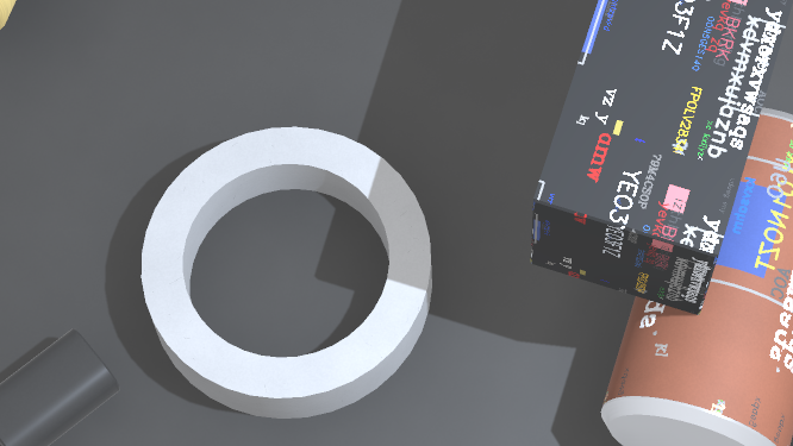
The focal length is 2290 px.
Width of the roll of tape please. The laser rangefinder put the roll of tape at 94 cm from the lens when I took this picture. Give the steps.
Distance from the camera = 94.0 cm, as given
Edge pixels: (142, 272), (431, 272)
Apparent span = 431 - 142 = 289 px
Actual span = distance from the camera * apparent span / focal length = 94.0 * 289 / 2290 = 11.9 cm
